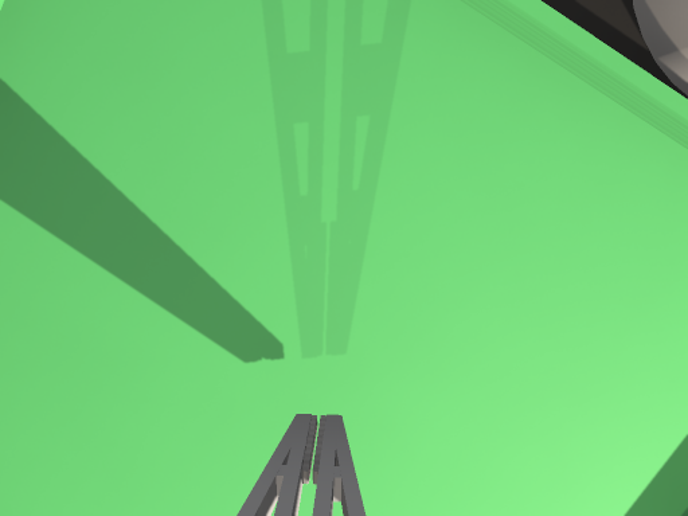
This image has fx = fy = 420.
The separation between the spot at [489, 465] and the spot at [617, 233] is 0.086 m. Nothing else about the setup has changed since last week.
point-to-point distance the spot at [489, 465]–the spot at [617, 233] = 0.086 m
